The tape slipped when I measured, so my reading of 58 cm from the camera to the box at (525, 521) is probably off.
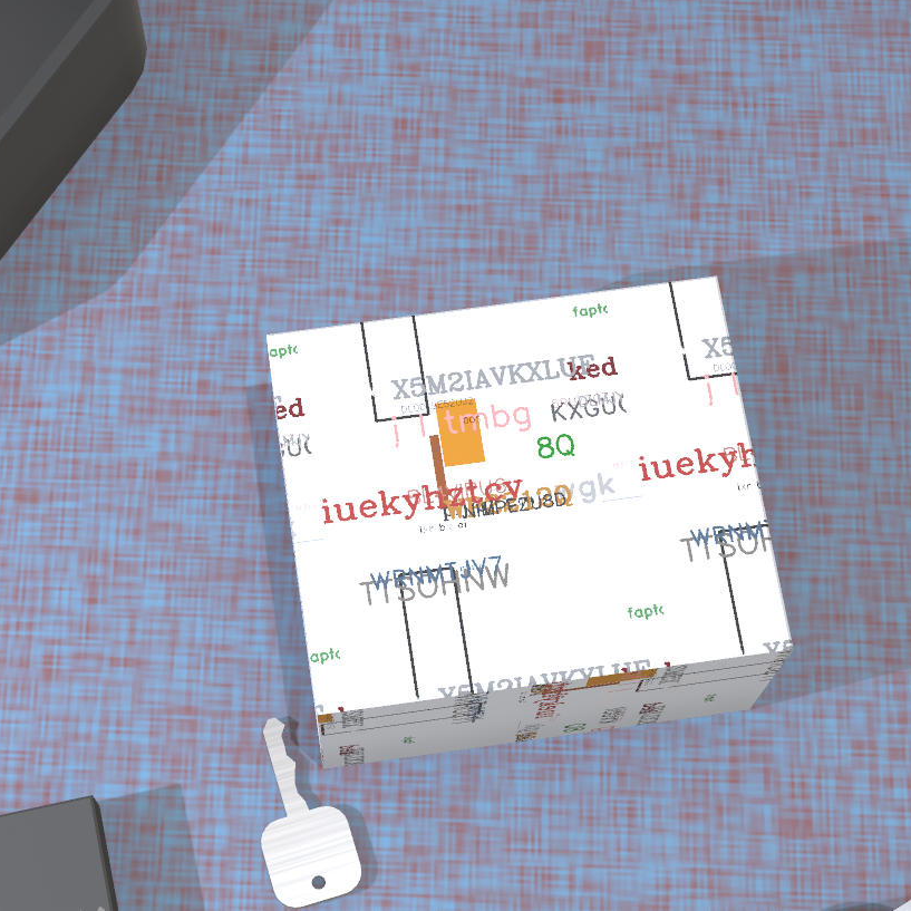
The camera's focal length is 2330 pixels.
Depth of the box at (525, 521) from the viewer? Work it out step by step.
Real size ~ 12.8 cm
Endpoints: (295, 551), (760, 489)
Apparent size = sqrt((760 - 295)**2 + (551 - 489)**2) = 469 px
Distance = focal length * real size / apparent size = 2330 * 12.8 / 469 = 63.6 cm
